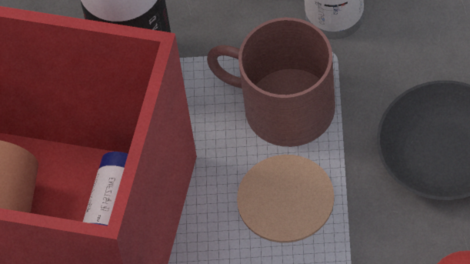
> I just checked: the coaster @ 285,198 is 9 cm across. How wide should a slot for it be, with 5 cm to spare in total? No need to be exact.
14 cm.
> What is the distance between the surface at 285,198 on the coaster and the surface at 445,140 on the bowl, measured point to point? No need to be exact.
16 cm.
